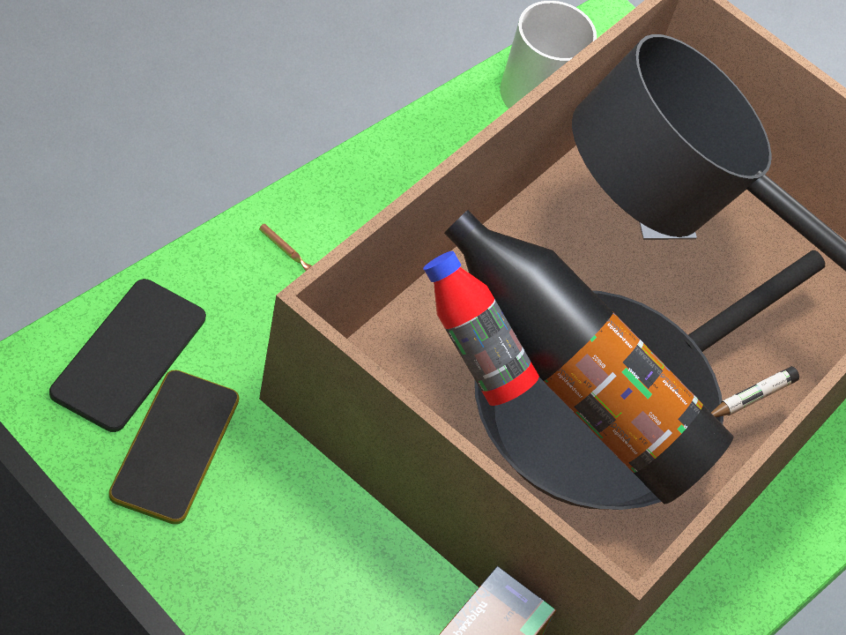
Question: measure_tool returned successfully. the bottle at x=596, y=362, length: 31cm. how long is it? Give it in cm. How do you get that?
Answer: Real size = 31.0 cm (given)
Answer: 31.0 cm
